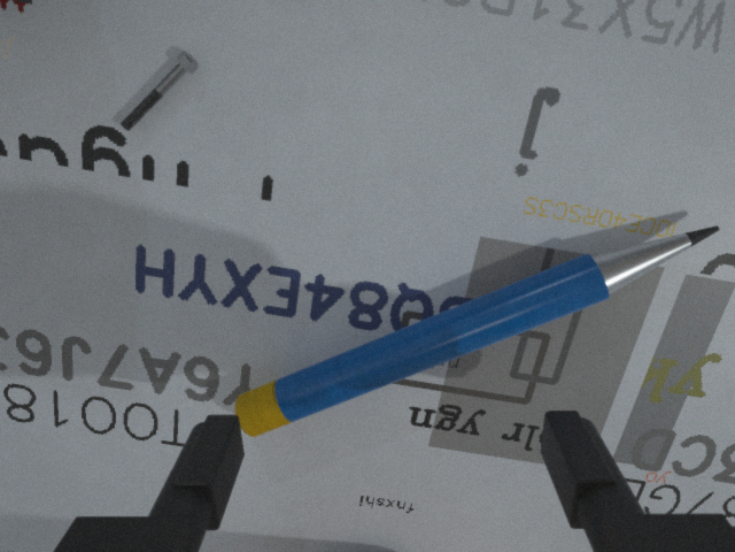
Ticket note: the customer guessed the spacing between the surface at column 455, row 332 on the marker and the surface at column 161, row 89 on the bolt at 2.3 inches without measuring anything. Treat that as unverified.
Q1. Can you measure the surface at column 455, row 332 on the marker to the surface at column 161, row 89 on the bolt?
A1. 4.1 inches

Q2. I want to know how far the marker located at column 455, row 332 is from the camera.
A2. 6 inches

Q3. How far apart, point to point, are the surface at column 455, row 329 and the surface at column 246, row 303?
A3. 2.5 inches

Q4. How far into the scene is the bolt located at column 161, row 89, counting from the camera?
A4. 5.5 inches

